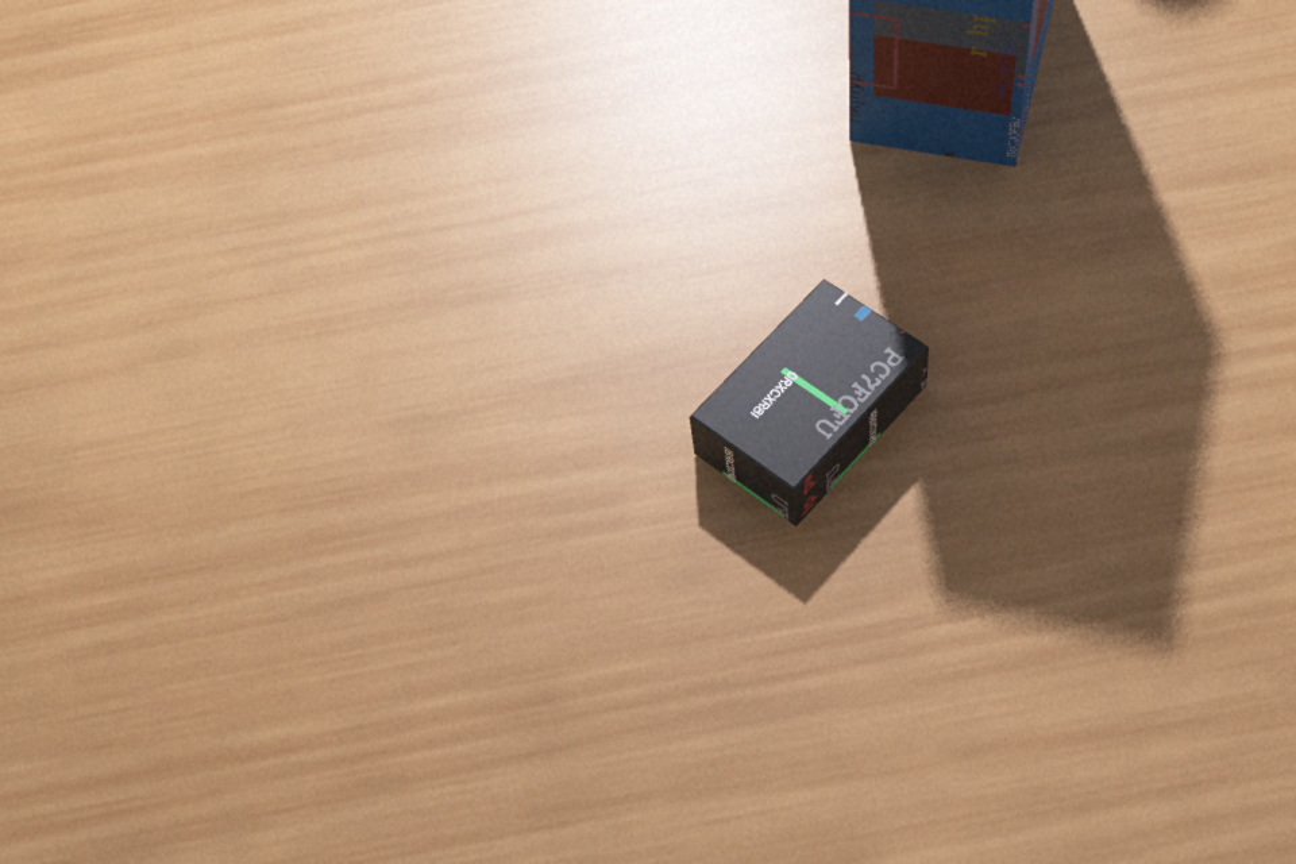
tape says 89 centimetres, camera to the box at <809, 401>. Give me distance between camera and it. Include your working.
Depth = 89.0 cm (your figure)
Answer: 89.0 cm
